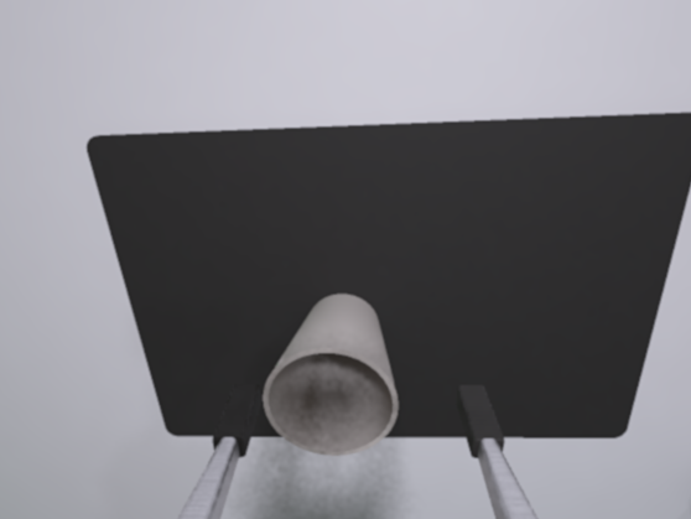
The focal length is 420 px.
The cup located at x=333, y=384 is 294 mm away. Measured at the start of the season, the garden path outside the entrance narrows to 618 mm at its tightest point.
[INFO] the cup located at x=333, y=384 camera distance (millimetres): 294
